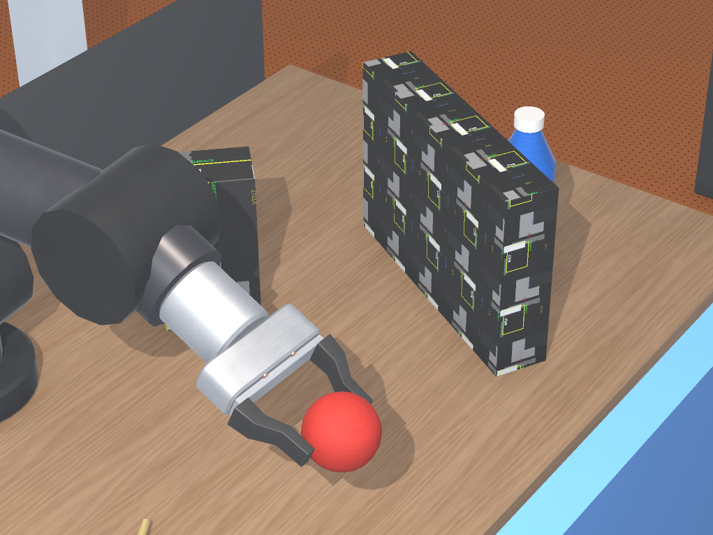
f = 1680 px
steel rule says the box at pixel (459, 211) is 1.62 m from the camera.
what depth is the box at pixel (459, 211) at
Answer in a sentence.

That's given as 1.62 m.

